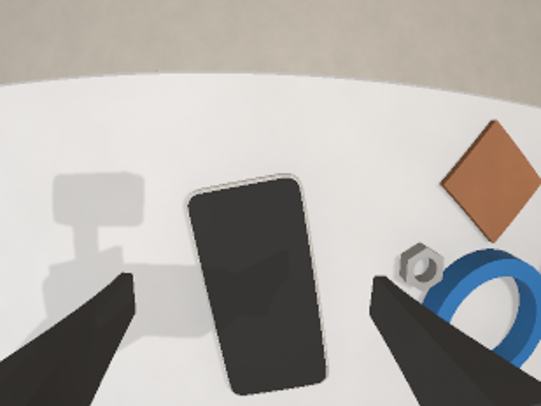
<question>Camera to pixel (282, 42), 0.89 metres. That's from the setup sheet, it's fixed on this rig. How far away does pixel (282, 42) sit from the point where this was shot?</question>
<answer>0.89 metres</answer>
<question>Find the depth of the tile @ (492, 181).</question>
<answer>0.242 metres</answer>
